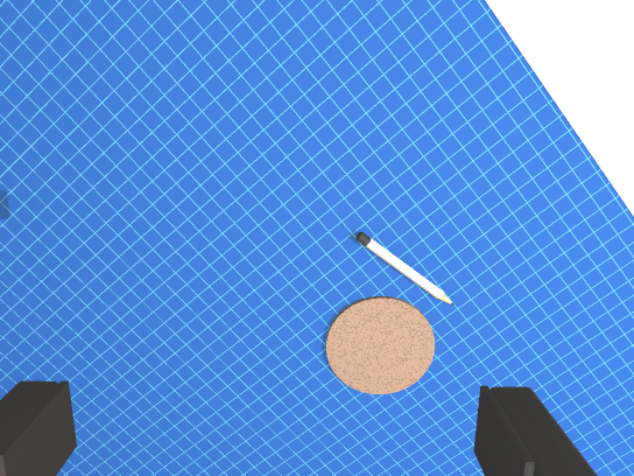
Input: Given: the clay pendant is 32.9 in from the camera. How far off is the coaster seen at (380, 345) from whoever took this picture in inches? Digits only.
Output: 16.5
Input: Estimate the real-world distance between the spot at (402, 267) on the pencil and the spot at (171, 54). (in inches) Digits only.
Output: 9.6
